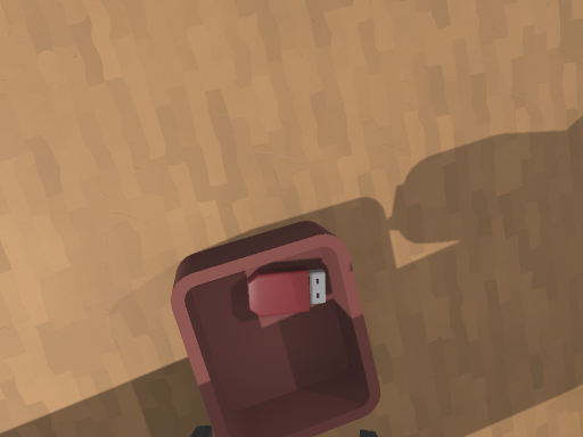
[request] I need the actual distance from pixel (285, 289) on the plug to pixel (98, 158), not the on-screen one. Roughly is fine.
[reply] 13 cm
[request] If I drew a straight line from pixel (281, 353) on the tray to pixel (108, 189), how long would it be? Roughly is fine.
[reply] 14 cm
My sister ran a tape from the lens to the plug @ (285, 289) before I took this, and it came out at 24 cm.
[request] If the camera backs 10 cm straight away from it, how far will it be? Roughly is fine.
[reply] 34 cm
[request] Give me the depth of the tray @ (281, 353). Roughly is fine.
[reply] 26 cm
